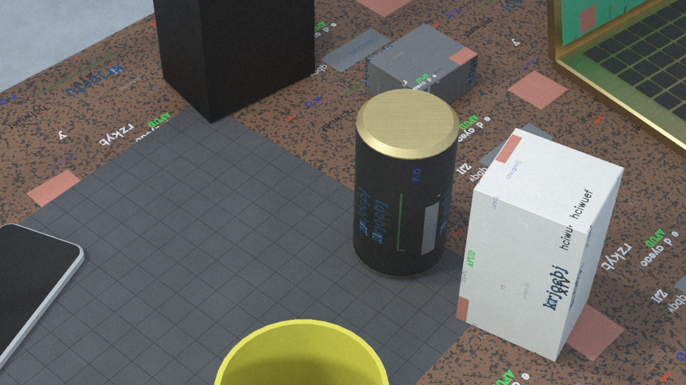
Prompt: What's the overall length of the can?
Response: Approx. 132 mm

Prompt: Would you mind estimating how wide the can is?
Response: Approx. 64 mm

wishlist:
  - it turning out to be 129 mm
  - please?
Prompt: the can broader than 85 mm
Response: Nope

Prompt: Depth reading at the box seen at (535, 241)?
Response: Approx. 638 mm

